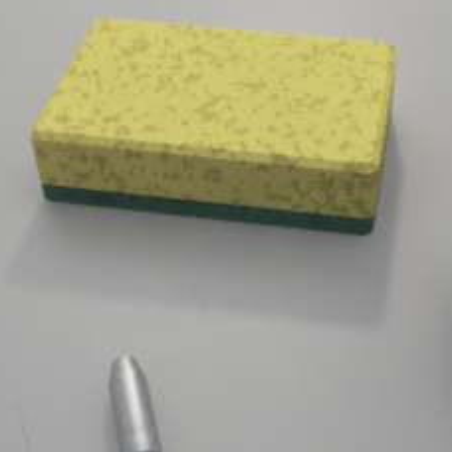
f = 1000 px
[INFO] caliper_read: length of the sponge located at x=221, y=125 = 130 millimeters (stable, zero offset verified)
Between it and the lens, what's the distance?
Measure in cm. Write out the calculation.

Physical span = 13.0 cm (from the question)
Endpoints: (47, 103), (384, 140)
Span in pixels = sqrt((384 - 47)^2 + (140 - 103)^2) = 339 px
Depth = focal length * physical span / span in pixels = 1000 * 13.0 / 339 = 38.3 cm
